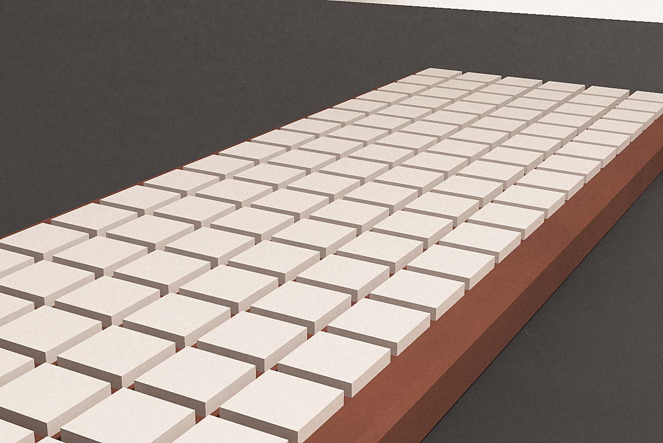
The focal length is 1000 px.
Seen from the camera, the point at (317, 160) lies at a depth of 32 centimeters.
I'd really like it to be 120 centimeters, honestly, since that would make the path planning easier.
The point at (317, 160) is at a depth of 32 centimeters.
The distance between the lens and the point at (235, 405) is 17.5 centimeters.
